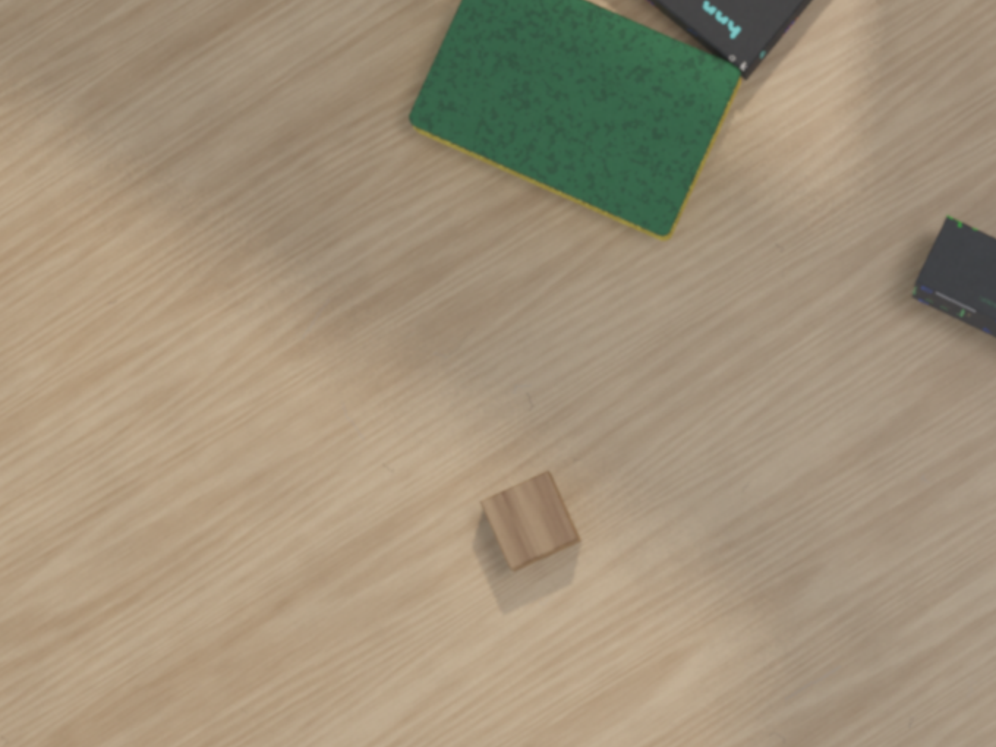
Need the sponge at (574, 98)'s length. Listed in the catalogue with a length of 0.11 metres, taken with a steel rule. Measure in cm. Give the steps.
True size = 11.0 cm (given)
No estimate is needed, so the answer is 11.0 cm.
